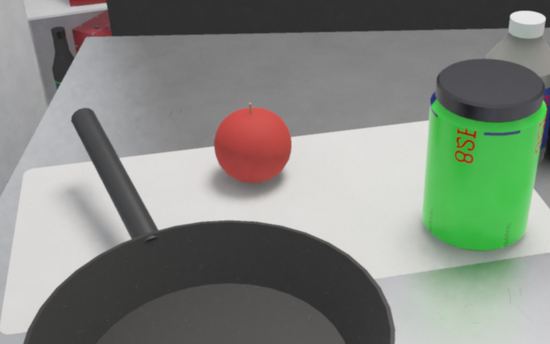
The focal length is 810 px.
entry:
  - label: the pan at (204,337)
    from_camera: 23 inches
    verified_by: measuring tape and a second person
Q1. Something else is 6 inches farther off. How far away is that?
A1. 29 inches.

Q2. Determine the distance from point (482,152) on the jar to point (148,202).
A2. 12 inches.

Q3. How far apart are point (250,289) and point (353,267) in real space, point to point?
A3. 4 inches.

